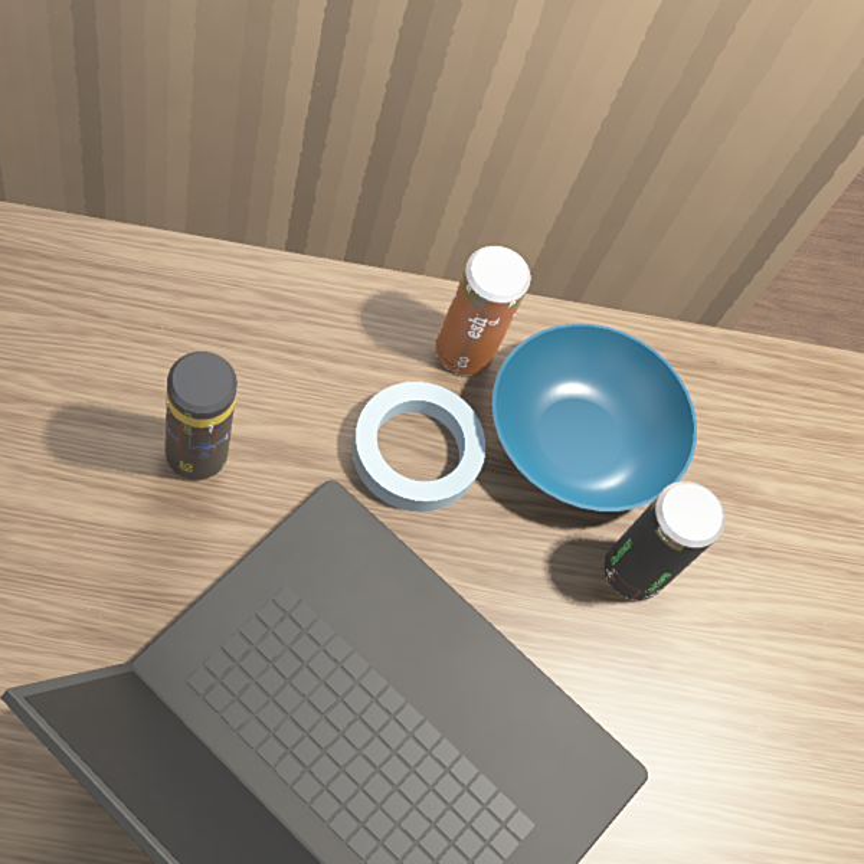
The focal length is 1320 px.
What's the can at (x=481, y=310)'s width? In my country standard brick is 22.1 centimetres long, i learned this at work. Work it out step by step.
Depth ≈ 108.5 cm
Edges: (454, 298), (509, 324)
Size in pixels = √((509 - 454)² + (324 - 298)²) = 61 px
Actual size = depth × size in pixels / focal length = 108.5 × 61 / 1320 = 5.0 cm
